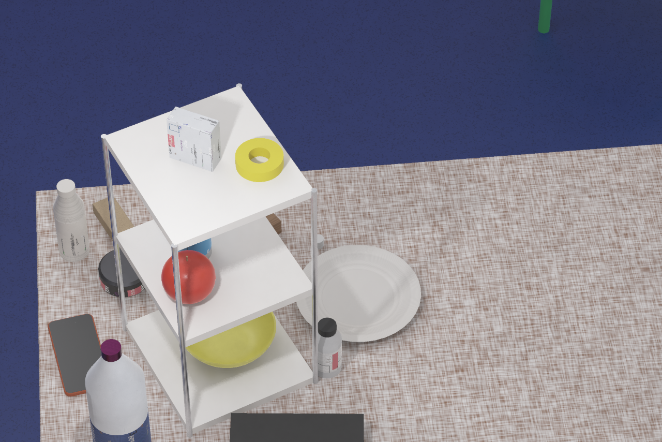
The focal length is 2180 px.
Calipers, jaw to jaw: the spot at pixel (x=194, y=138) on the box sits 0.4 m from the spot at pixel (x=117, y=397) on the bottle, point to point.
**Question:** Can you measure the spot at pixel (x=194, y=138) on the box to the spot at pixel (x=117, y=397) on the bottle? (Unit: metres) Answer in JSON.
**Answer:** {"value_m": 0.4}

